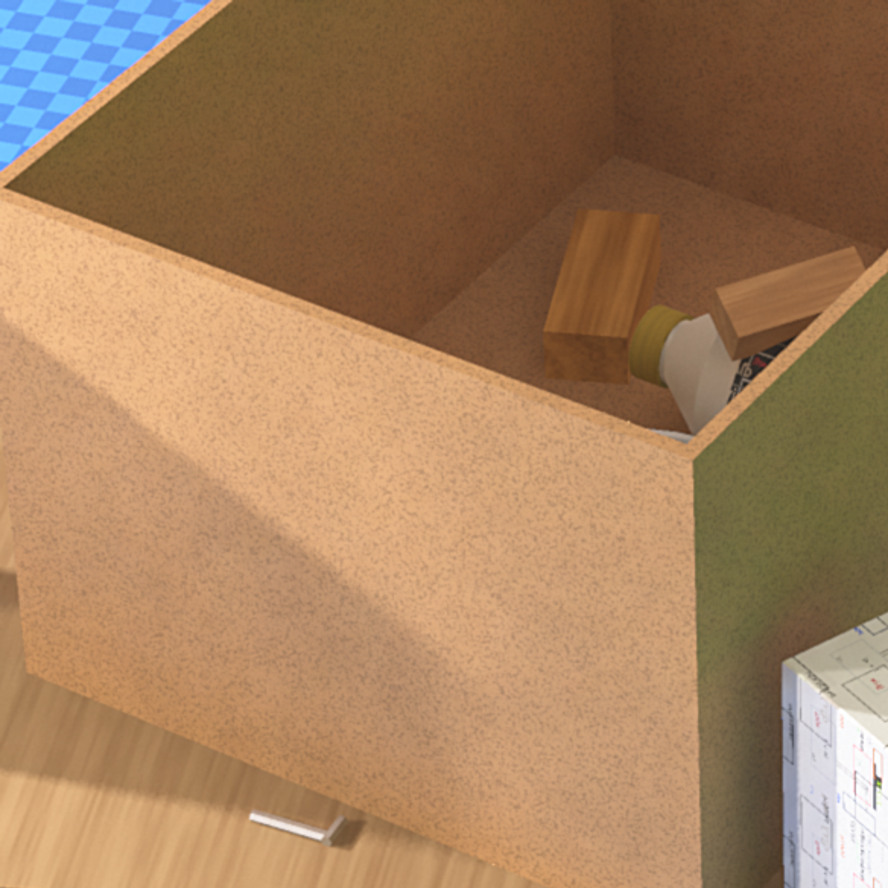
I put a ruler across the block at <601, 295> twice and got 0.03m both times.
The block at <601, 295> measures 0.03m across.
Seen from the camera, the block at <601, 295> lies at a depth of 2.1m.
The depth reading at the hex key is 1.92m.
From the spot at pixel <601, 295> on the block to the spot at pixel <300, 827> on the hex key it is 0.25m.
